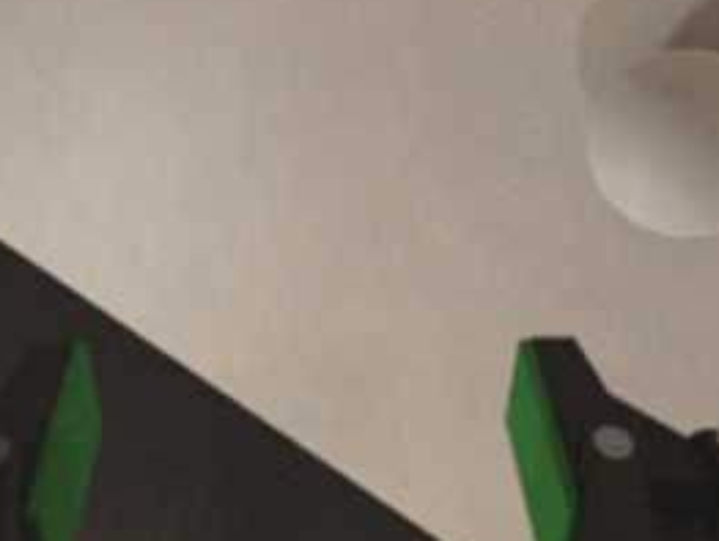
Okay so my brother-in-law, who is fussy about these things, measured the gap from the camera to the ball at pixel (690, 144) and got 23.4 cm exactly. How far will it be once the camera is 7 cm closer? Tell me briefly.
It works out to 16.4 cm.

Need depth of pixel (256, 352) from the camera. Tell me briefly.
That's 42 cm.

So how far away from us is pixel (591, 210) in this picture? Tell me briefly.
That's 31.7 cm.

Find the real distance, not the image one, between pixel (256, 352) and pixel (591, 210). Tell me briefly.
It comes to 17.7 cm.

